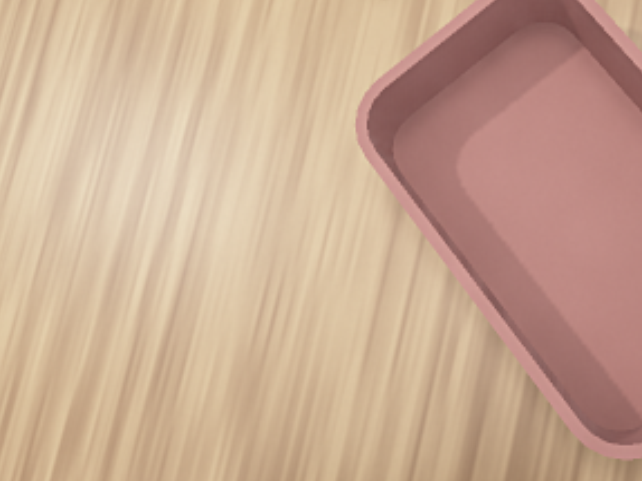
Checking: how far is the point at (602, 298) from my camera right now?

About 24.8cm

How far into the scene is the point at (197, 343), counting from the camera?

About 29.6cm

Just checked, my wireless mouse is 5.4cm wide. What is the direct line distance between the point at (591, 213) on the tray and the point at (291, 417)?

About 12.4cm

